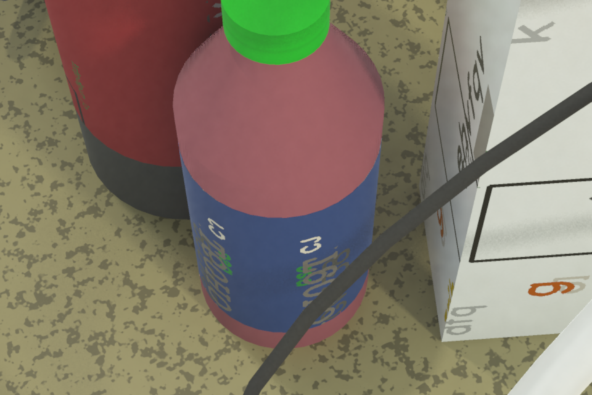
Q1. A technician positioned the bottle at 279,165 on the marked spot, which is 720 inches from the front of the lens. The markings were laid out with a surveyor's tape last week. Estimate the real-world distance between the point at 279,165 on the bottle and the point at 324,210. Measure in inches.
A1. About 1 inch, straight-line.

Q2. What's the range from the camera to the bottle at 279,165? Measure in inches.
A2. Roughly 14 inches. The 720 inches figure must have the wrong number or unit.

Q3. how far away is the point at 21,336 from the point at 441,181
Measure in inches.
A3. Roughly 7 inches in a straight line.

